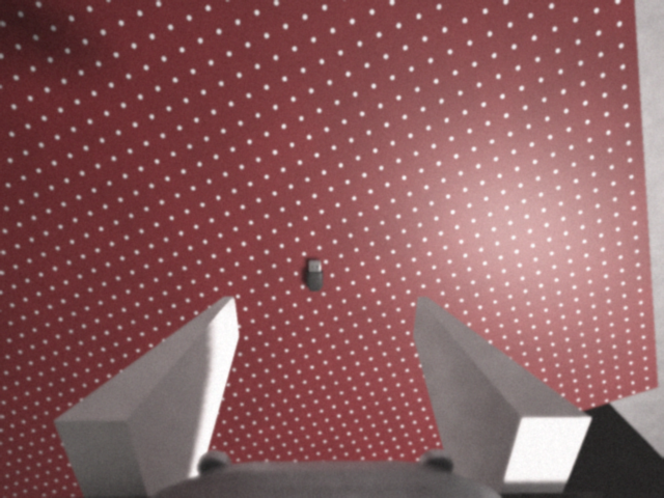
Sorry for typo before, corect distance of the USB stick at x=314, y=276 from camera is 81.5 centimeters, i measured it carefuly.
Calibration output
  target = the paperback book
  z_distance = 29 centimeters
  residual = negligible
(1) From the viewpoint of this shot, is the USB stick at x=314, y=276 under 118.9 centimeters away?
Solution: yes
